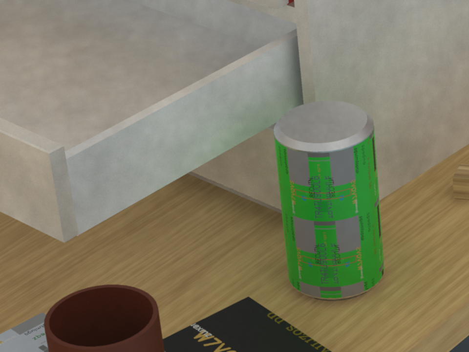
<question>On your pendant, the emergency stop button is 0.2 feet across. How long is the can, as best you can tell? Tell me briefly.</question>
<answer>I make the can about 0.4 feet.</answer>
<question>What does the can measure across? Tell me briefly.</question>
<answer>0.2 feet, roughly.</answer>
